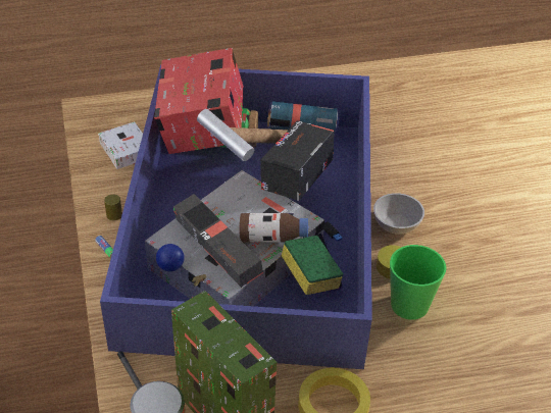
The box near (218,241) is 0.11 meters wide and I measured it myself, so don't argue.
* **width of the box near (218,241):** 0.11 meters
